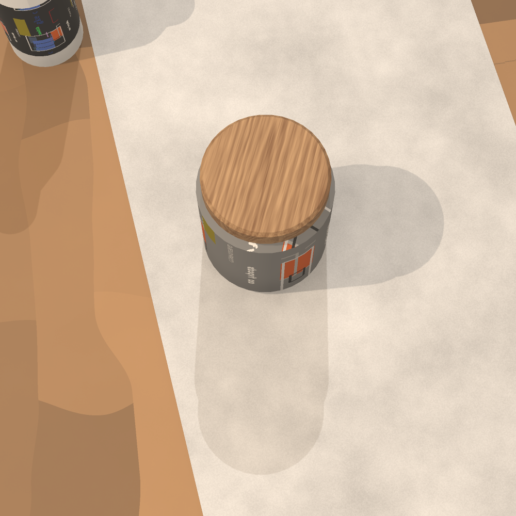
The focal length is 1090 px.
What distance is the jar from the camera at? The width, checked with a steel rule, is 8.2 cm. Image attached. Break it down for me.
Actual span ≈ 8.2 cm (your figure)
Edge pixels: (197, 203), (333, 203)
Apparent span = 333 − 197 = 136 px
Distance from the camera = focal length × actual span / apparent span = 1090 × 8.2 / 136 = 65.7 cm
